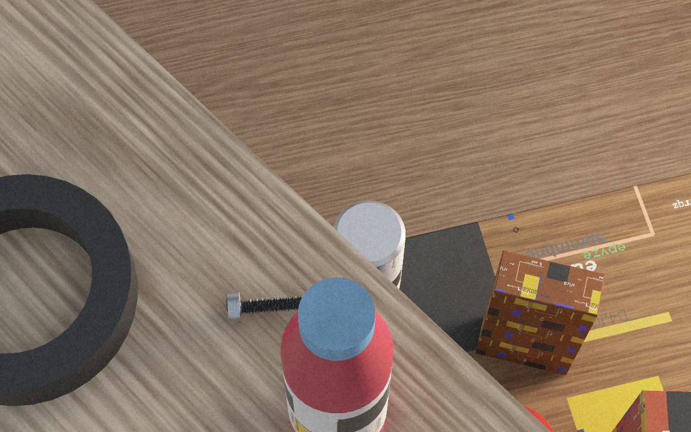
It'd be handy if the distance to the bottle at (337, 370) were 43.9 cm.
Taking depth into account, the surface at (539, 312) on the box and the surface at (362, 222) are 18 cm apart.
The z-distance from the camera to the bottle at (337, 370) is 52 cm.
